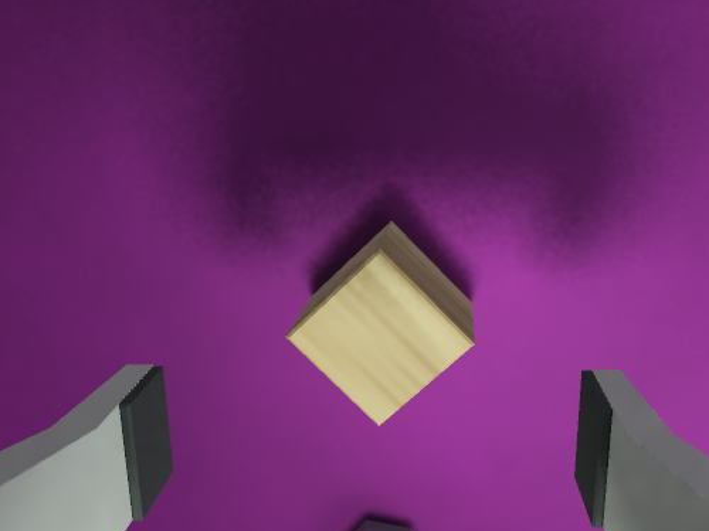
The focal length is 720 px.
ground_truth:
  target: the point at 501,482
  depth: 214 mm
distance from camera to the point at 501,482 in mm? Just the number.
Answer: 214
